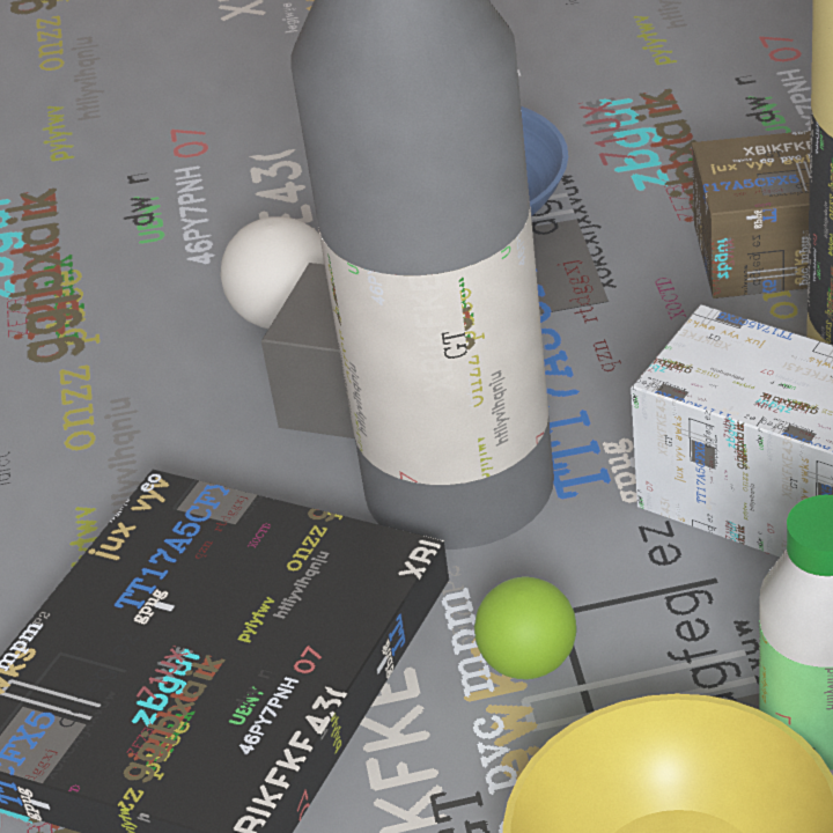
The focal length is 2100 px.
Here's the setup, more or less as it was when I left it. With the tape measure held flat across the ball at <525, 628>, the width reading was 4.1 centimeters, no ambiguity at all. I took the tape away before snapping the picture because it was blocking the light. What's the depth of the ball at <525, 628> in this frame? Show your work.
Actual span = 4.1 cm (your figure)
Opposite edges: (474, 628), (575, 628)
Span in pixels = 575 - 474 = 101 px
Distance from the camera = focal length * actual span / span in pixels = 2100 * 4.1 / 101 = 85.2 cm
